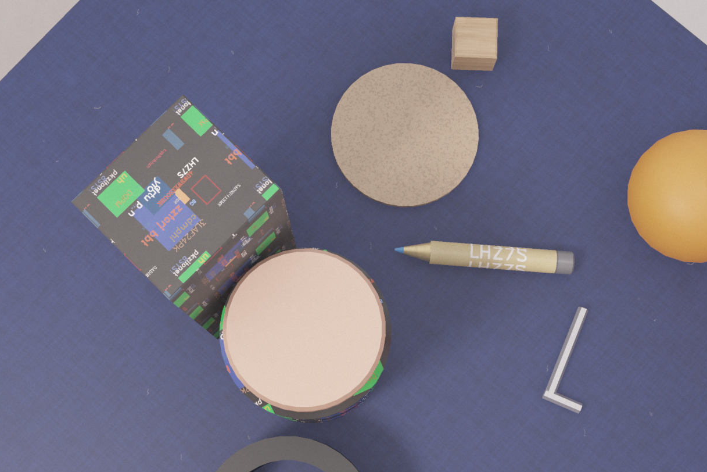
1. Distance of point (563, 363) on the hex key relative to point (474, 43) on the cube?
206 mm
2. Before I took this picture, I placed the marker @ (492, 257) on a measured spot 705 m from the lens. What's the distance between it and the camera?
It looks closer to 705 mm, so I'd double-check that 705 m.
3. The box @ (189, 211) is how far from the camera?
521 mm
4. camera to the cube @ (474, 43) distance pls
717 mm
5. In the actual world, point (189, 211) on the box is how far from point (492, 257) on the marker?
246 mm
